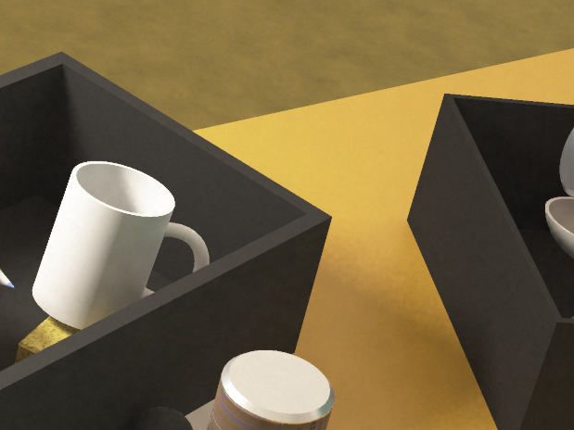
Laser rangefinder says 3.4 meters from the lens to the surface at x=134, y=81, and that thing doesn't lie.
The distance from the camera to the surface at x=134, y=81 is 3.4 meters.
